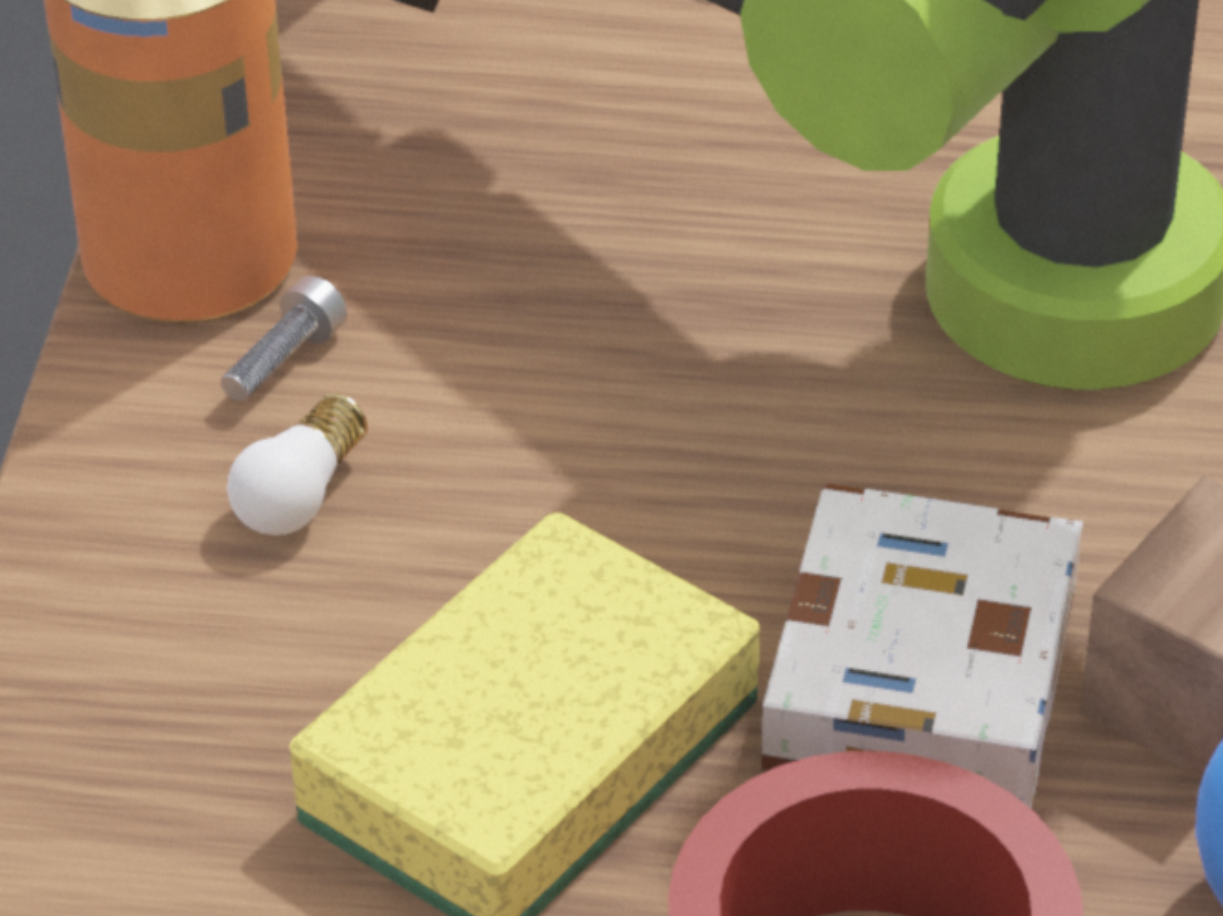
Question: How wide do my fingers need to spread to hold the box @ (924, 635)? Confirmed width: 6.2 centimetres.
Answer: 6.2 centimetres

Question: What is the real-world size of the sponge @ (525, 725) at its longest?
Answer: 9.7 centimetres

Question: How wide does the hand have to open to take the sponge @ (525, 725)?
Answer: 6.5 centimetres

